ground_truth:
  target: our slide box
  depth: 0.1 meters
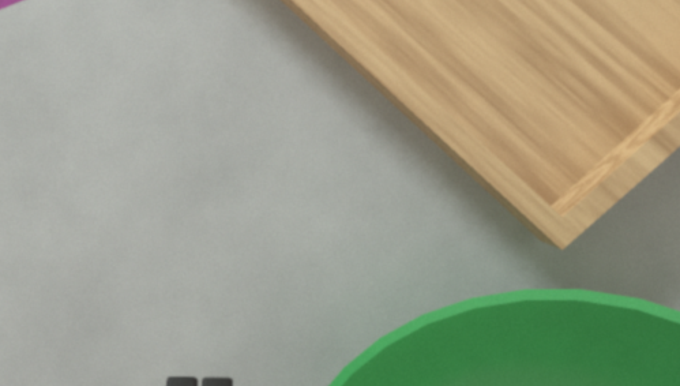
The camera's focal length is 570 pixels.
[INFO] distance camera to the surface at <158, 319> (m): 0.22
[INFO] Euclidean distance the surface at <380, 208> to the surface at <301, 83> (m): 0.05
